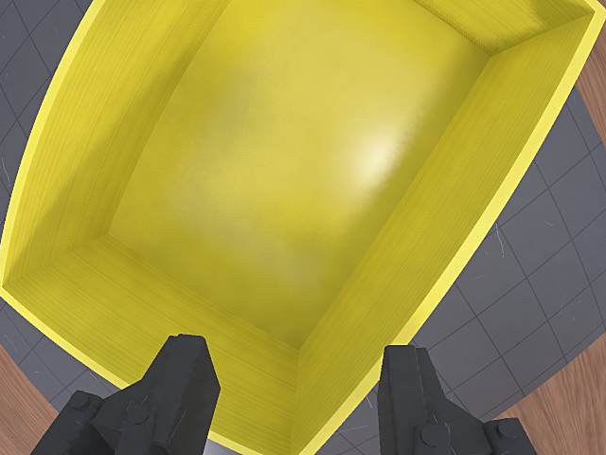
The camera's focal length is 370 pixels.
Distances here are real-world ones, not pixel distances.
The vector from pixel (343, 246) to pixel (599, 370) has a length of 8.9 inches.
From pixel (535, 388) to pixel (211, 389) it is 9.2 inches.
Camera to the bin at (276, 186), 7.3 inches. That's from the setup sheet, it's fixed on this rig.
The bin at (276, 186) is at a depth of 7.3 inches.
